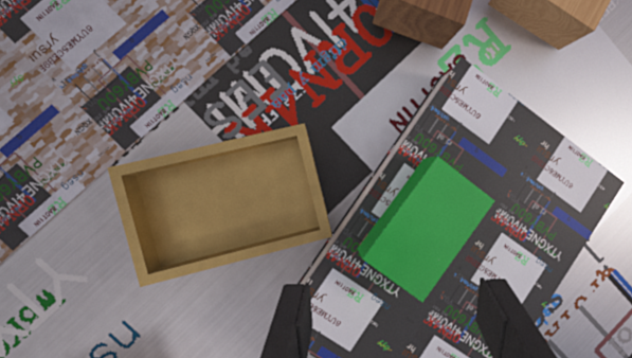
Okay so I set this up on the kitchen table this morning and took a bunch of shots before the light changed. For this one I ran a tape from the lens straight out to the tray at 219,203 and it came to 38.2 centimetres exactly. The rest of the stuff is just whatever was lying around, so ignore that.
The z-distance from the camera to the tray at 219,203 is 38.2 centimetres.
